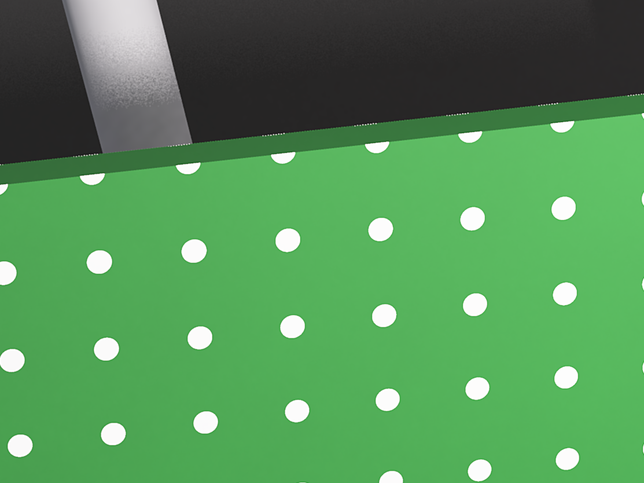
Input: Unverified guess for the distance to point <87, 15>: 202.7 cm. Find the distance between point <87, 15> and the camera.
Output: Close to 189.6 cm.
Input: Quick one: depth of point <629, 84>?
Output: That's 266.8 cm.
